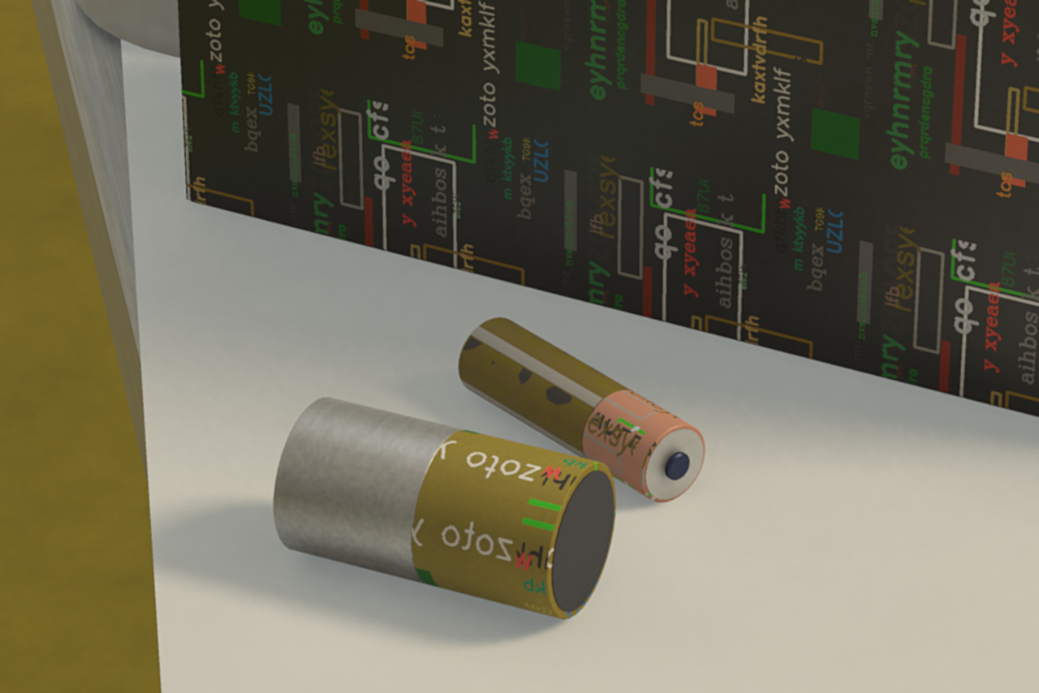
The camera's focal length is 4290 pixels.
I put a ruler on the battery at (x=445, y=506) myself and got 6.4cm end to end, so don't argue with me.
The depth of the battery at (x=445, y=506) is 78.9cm.
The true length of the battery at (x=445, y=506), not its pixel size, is 6.4cm.
